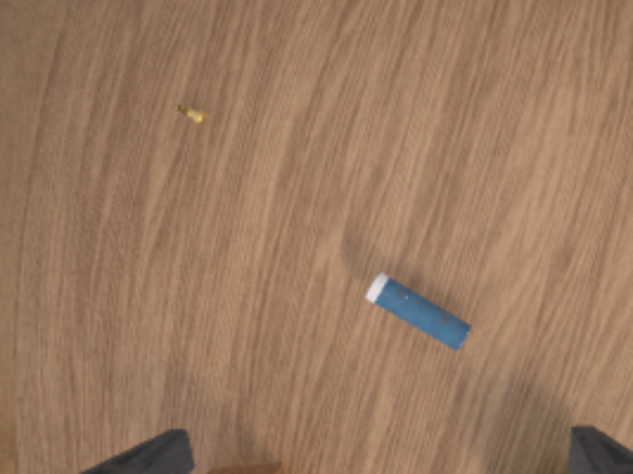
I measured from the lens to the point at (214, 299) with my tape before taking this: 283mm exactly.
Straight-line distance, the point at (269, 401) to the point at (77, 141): 188mm.
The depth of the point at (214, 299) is 283mm.
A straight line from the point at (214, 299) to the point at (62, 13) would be 1100mm long.
